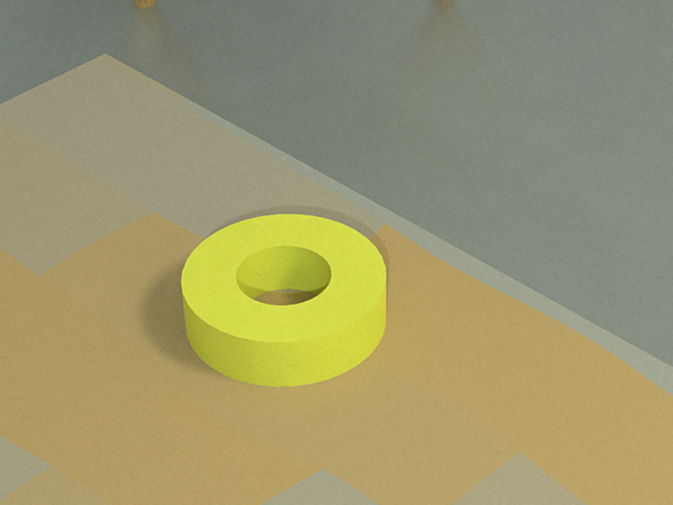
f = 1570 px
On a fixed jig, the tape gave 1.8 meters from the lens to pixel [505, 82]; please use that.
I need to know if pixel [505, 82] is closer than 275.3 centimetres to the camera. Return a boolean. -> True
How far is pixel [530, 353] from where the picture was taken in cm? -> 51.5
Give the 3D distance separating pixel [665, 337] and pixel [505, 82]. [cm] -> 46.2
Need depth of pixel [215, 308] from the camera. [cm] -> 50.6
